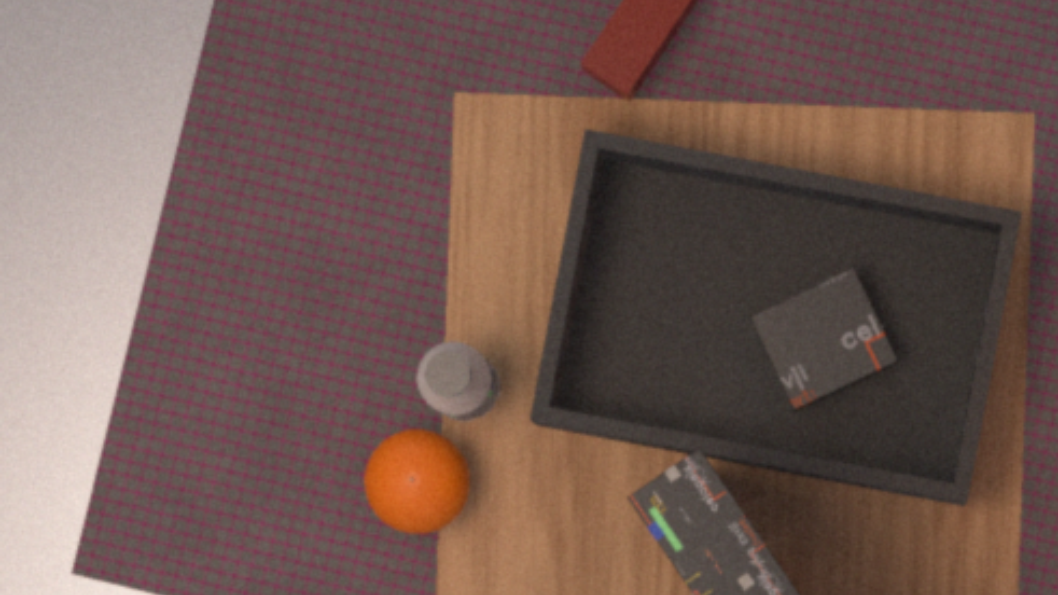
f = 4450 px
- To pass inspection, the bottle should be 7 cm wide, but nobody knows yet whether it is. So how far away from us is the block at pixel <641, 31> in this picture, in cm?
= 303
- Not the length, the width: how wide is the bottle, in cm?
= 5
